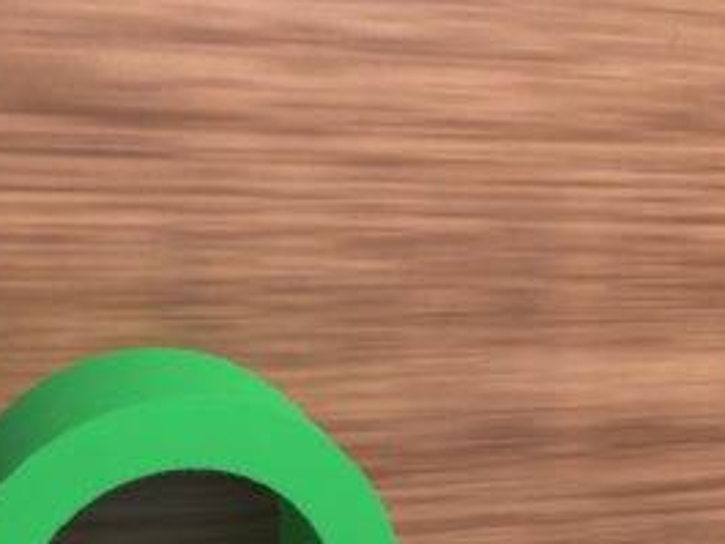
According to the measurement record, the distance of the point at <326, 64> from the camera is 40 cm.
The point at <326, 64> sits 40 cm from the camera.
